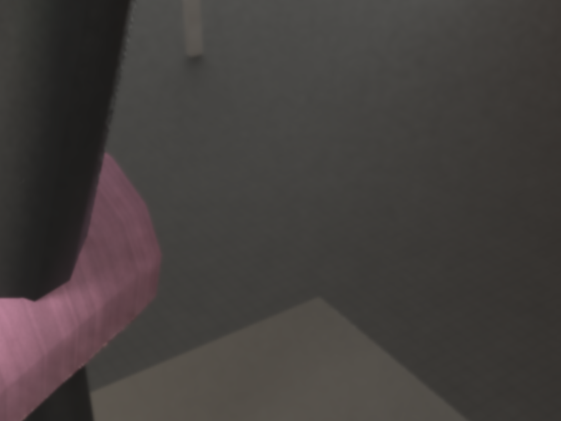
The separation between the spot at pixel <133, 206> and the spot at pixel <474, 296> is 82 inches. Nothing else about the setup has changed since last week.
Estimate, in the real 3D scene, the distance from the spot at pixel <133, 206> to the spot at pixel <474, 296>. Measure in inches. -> Straight-line distance, the spot at pixel <133, 206> to the spot at pixel <474, 296>: 82 inches.
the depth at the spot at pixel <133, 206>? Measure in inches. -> Seen from the camera, the spot at pixel <133, 206> lies at a depth of 13.8 inches.
